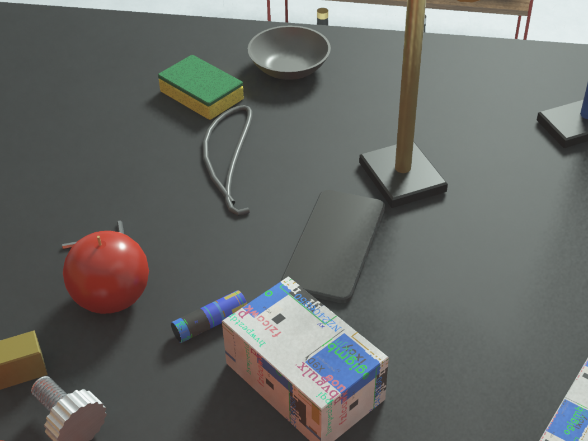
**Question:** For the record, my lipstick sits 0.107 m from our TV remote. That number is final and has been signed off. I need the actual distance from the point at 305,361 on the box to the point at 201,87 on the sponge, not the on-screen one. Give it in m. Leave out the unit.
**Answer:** 0.448

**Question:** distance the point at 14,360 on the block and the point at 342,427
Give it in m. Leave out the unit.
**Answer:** 0.286

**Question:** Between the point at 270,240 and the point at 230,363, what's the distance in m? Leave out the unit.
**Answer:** 0.163

